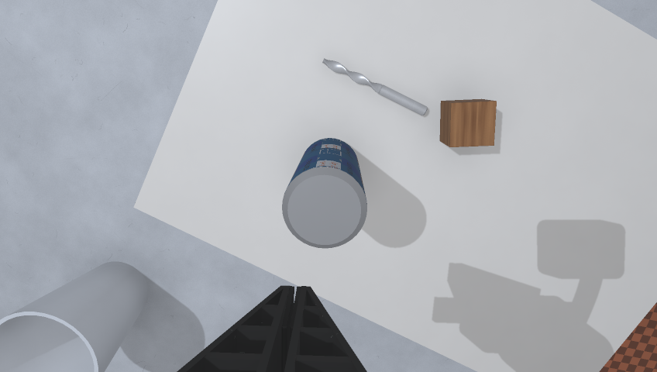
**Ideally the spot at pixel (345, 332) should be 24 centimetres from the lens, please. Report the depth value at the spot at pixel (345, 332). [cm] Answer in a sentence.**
Seen from the camera, the spot at pixel (345, 332) lies at a depth of 42.2 centimetres.

